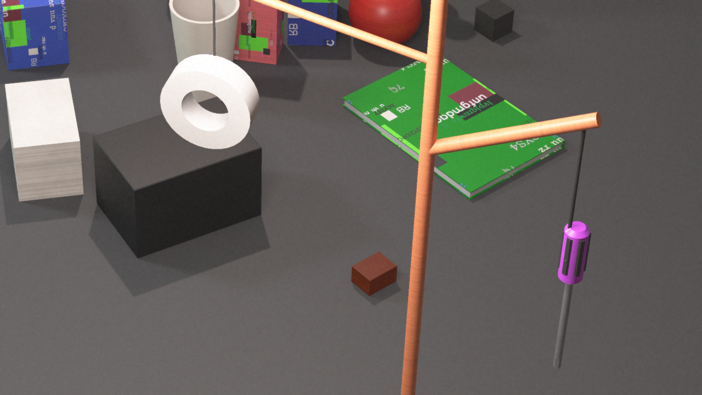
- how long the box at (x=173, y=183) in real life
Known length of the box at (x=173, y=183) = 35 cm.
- 35 cm
